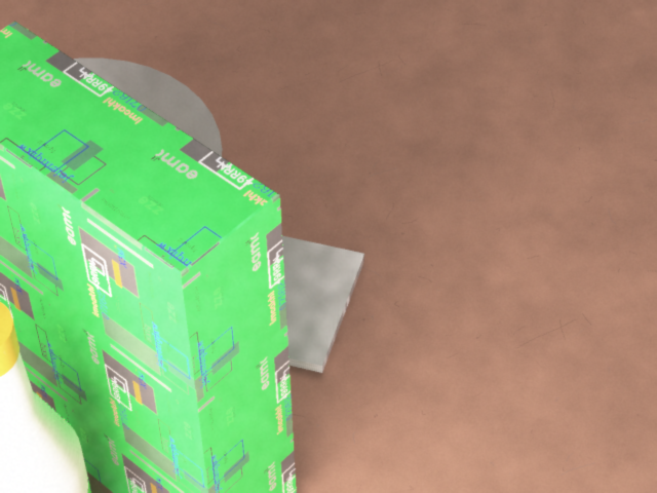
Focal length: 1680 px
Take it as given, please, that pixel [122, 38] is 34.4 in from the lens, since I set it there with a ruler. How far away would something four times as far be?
137.6 in
